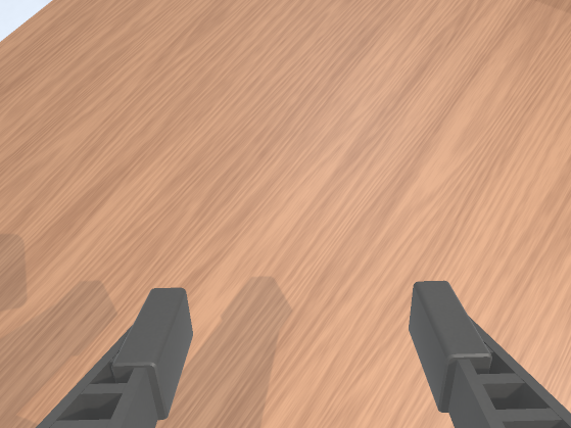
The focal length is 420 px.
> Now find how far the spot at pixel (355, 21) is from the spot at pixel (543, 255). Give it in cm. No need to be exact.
19 centimeters
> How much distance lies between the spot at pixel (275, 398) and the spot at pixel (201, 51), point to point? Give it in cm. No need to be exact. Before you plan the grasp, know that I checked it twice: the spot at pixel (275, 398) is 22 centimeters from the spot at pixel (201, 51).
22 centimeters
